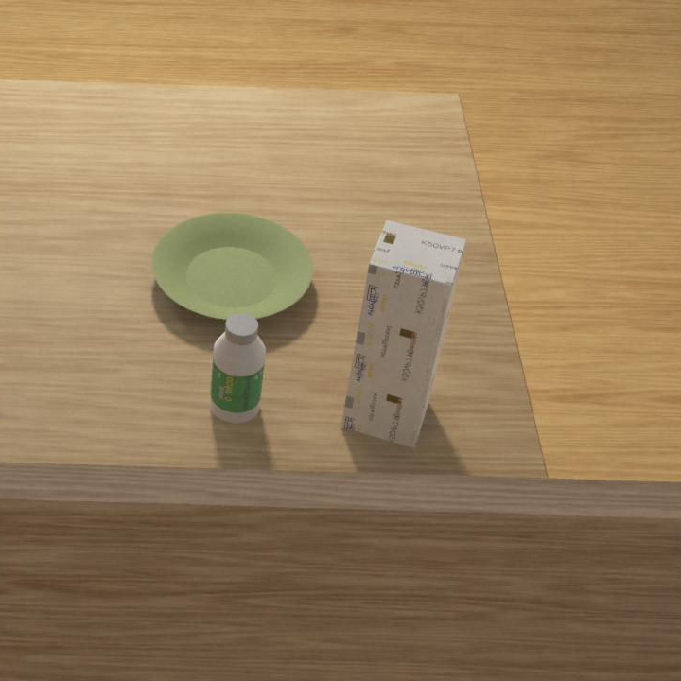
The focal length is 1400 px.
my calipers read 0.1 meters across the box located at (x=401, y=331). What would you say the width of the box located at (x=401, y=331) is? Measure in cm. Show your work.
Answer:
Real size = 10.0 cm (as stated)
No estimate is needed, so the answer is 10.0 cm.
